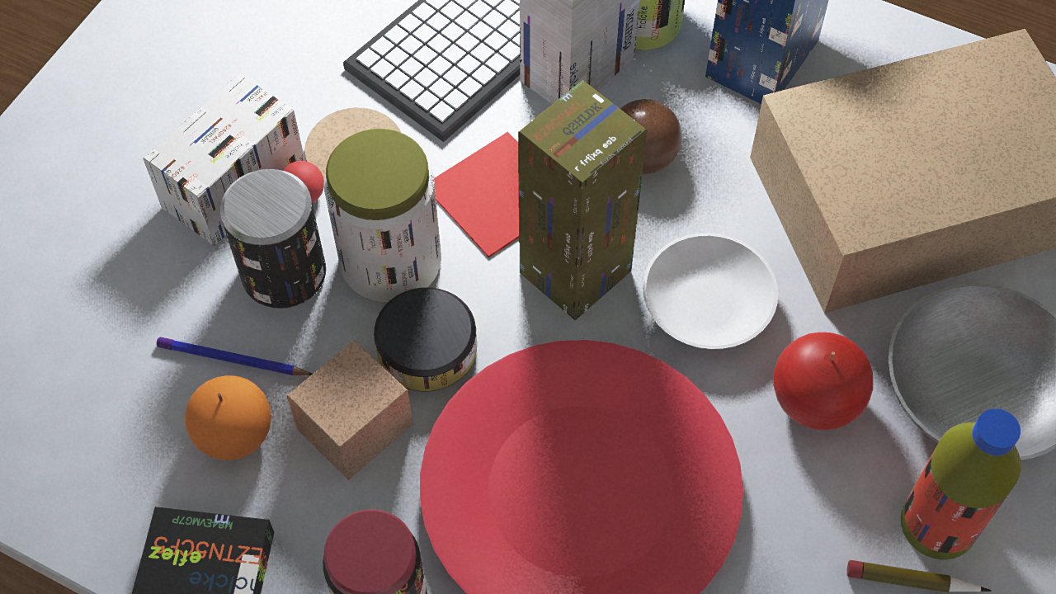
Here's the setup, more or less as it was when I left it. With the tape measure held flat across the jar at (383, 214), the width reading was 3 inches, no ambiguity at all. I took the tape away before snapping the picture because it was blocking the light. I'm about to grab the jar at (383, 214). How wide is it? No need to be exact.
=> 3 inches
